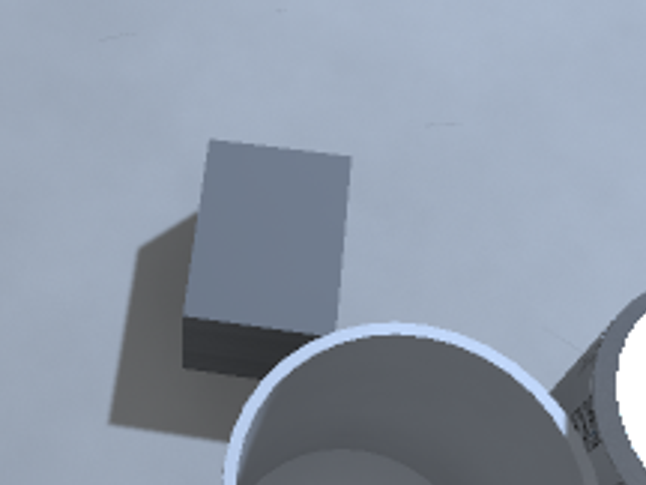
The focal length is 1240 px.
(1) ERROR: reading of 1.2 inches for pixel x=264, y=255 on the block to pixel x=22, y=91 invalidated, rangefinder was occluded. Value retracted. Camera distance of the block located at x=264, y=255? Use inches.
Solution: 14.8 inches
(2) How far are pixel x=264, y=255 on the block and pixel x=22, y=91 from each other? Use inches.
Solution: 5.1 inches
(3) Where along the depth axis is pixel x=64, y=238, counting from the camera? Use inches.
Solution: 16.7 inches
